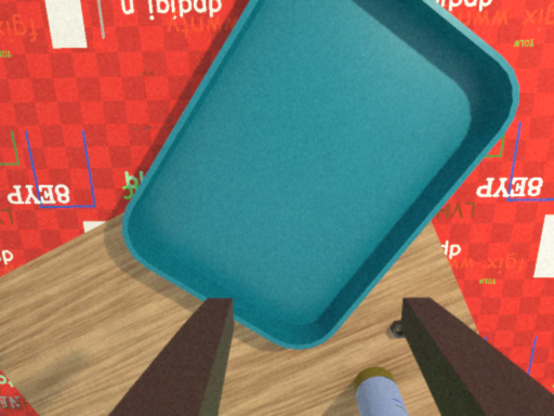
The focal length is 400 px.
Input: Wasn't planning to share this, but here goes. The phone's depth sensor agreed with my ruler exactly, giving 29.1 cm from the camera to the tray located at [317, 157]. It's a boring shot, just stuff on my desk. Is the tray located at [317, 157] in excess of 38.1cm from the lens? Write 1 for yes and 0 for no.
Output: 0
